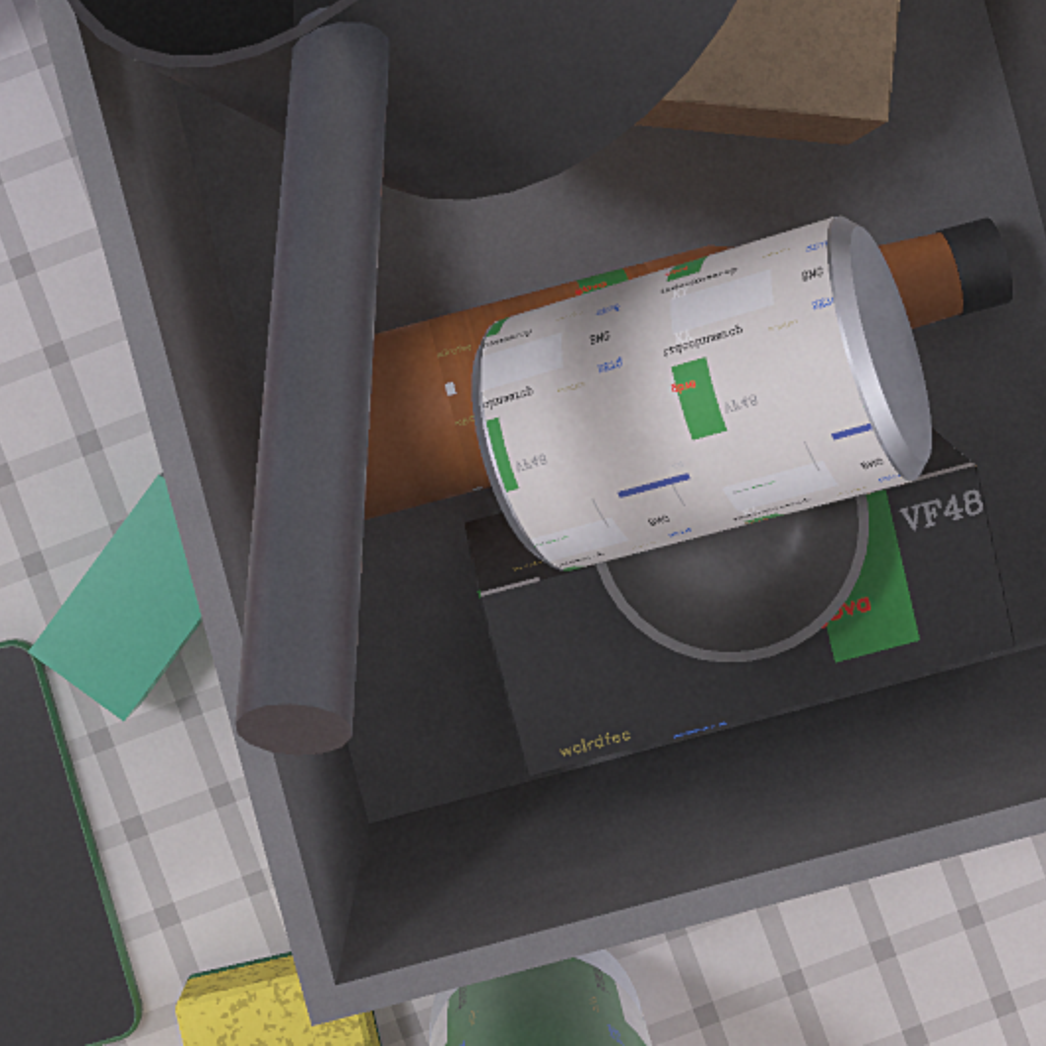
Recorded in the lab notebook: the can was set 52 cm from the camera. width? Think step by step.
Depth = 52.0 cm (as stated)
Opposite edges: (661, 270), (734, 526)
Span in pixels = sqrt((734 - 661)^2 + (526 - 270)^2) = 266 px
Focal length: about 2320 px
True span = depth * span in pixels / focal length = 52.0 * 266 / 2320 = 6.0 cm
